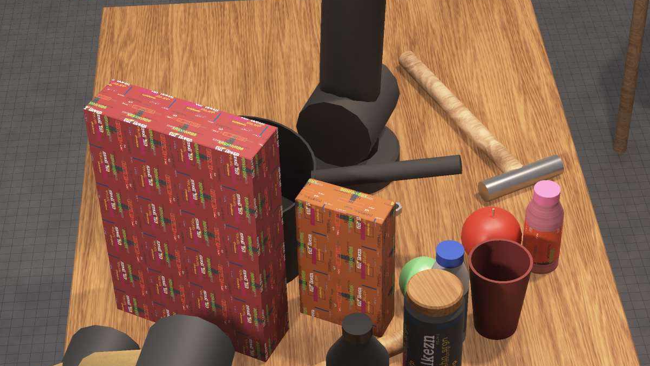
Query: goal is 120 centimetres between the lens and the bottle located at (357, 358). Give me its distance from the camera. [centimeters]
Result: 137 cm
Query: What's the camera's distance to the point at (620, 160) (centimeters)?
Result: 297 cm
